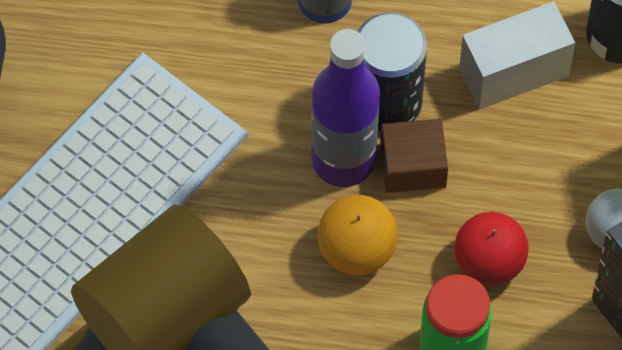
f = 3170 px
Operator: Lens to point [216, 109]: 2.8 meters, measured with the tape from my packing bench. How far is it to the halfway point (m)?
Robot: 1.4
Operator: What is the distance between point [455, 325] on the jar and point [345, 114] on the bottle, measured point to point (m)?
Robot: 0.2
